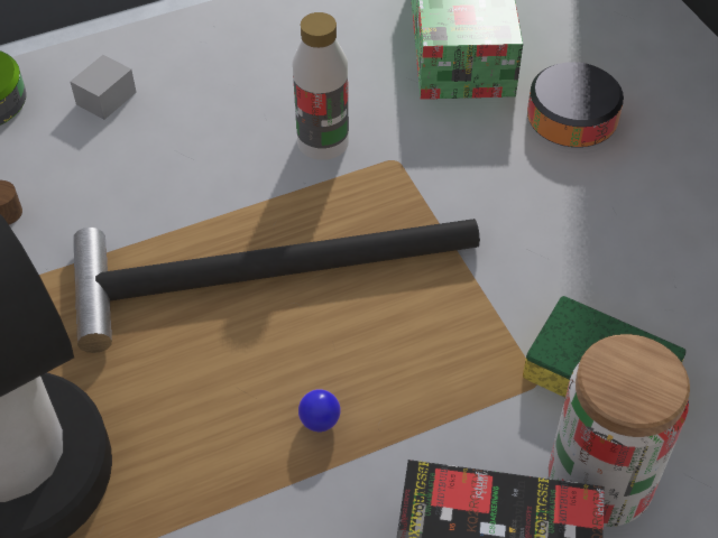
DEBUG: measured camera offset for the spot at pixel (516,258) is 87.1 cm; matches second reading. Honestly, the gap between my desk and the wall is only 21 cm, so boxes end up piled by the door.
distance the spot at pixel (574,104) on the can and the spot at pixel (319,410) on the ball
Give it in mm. 345
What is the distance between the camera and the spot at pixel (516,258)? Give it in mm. 871
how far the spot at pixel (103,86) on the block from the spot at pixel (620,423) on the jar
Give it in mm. 526
